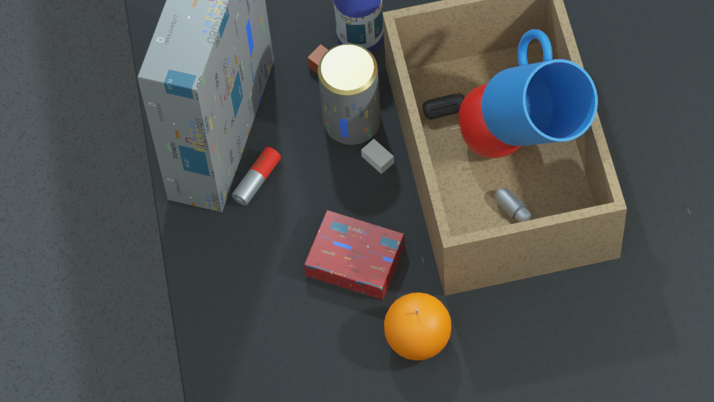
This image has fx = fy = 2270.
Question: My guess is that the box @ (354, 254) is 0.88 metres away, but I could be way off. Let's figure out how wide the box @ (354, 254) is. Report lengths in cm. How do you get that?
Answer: Distance from the camera ≈ 249.3 cm
Endpoints: (314, 241), (396, 267)
Apparent size = √((396 − 314)² + (267 − 241)²) = 86 px
Real size = distance from the camera × apparent size ÷ focal length = 249.3 × 86 ÷ 2270 = 9.4 cm
